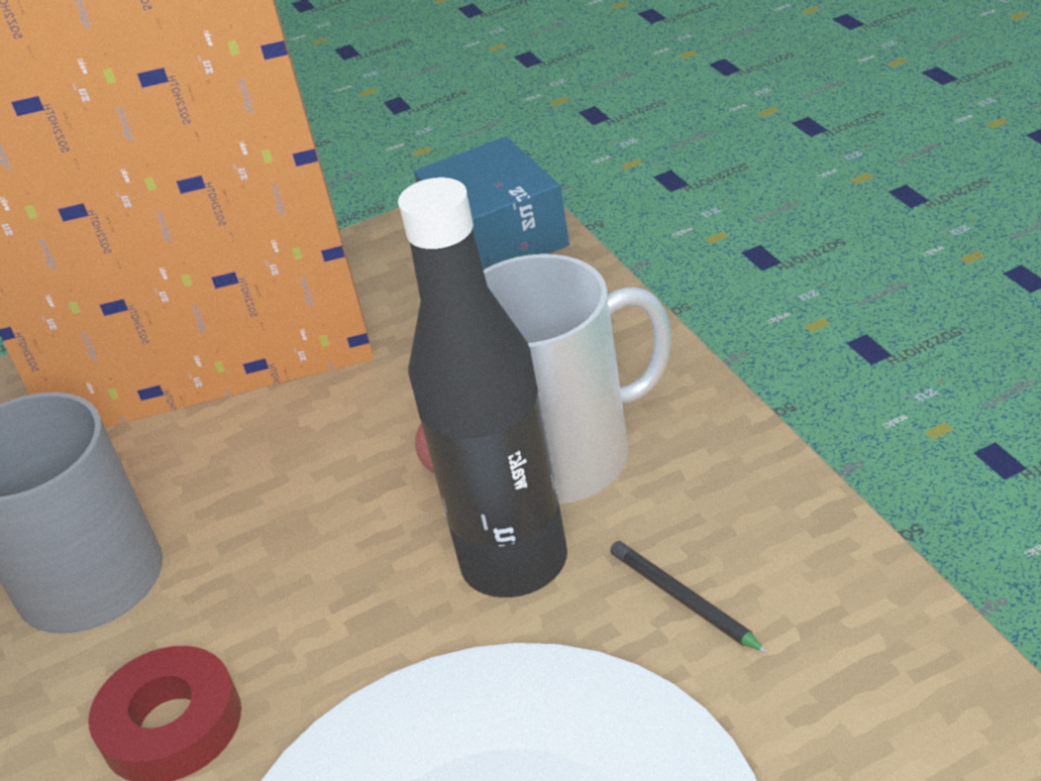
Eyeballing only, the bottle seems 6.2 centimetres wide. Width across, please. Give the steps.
Depth ≈ 67.3 cm
Edges: (416, 402), (534, 372)
Span in the image = √((534 − 416)² + (402 − 372)²) = 122 px
Focal length ≈ 1410 px
Physical span = depth × span in the image / focal length = 67.3 × 122 / 1410 = 5.8 cm
